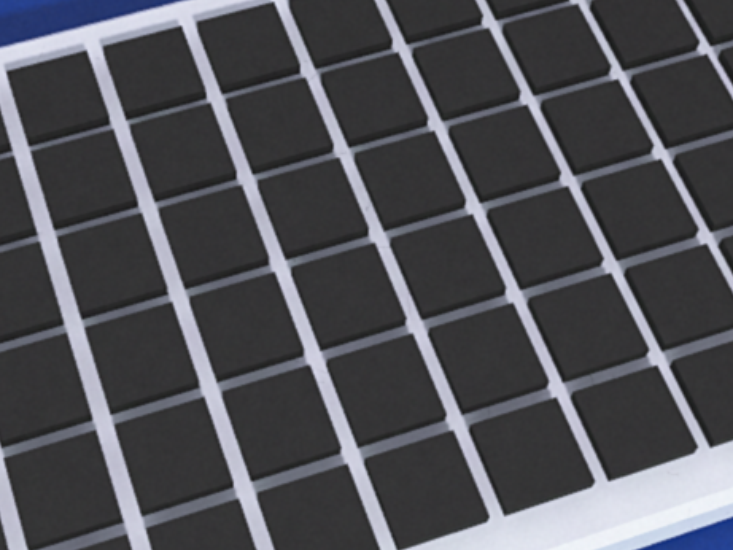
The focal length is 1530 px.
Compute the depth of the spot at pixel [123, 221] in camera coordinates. 27.3 centimeters
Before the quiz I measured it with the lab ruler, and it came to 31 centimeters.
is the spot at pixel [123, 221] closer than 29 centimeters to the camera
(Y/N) N
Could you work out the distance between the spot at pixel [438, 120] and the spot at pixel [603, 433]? 7.9 centimeters
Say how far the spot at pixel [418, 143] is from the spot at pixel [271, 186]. 3.3 centimeters
